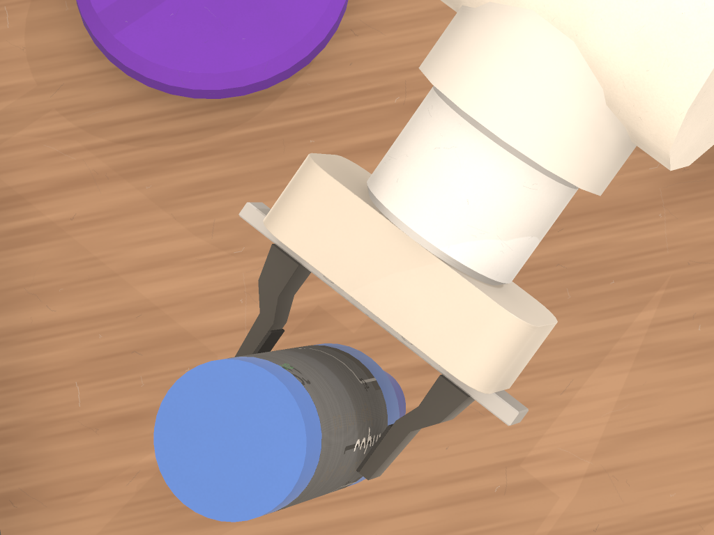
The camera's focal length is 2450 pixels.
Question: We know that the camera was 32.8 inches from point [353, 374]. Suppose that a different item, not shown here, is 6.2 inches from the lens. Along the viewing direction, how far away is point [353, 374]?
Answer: 32.8 inches

